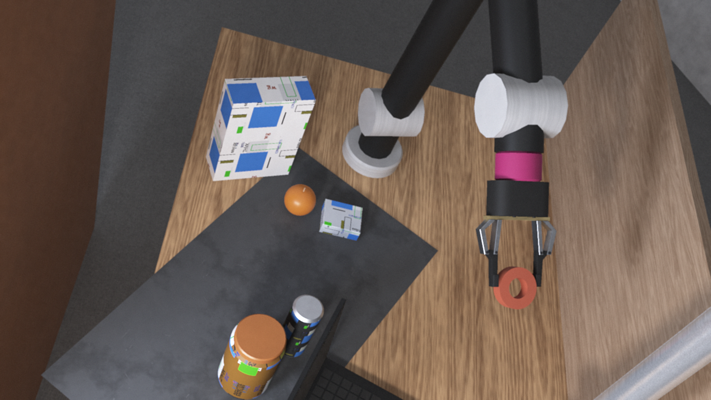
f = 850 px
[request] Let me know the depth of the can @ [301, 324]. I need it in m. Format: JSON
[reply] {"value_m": 1.39}
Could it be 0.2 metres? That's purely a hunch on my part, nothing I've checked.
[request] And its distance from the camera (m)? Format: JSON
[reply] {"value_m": 1.39}
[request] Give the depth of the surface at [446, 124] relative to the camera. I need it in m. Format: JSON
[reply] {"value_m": 1.95}
